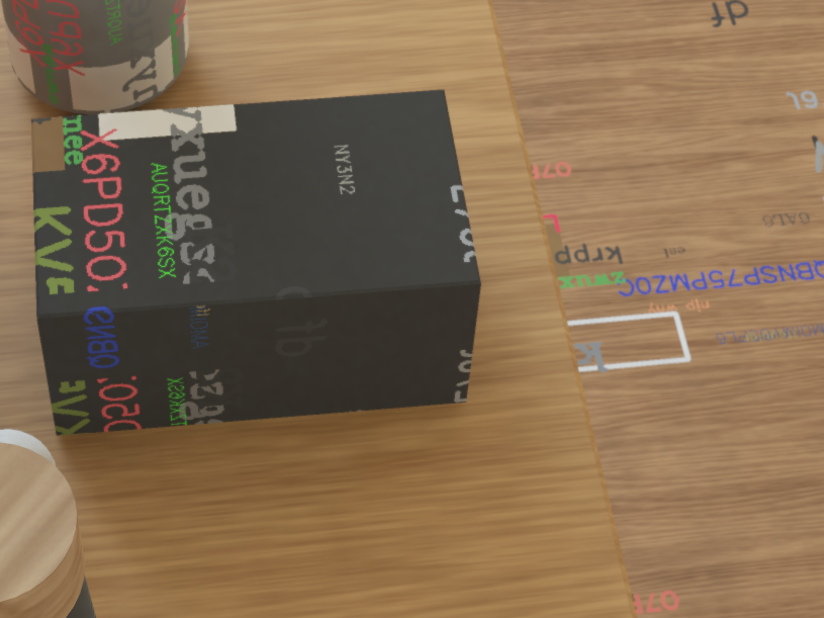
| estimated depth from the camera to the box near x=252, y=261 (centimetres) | 57.6 |
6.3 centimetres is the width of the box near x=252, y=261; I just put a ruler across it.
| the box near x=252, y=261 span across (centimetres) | 6.3 |
